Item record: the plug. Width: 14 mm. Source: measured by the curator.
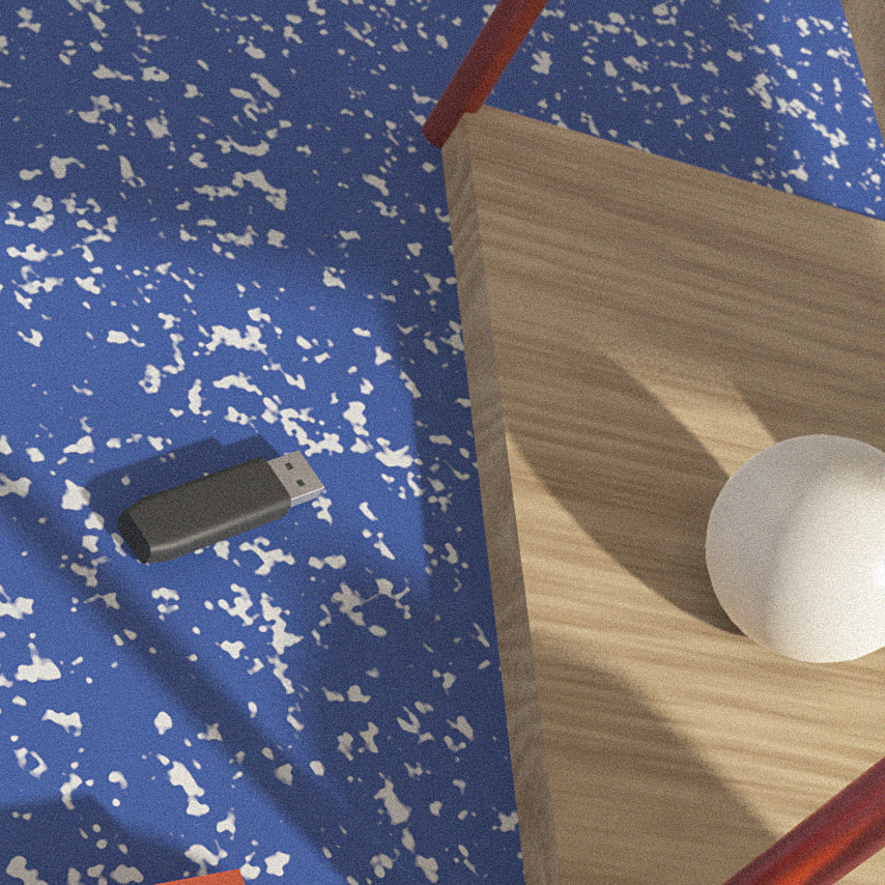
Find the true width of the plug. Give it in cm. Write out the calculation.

Actual size = 1.4 cm (as stated)
So the width is 1.4 cm.
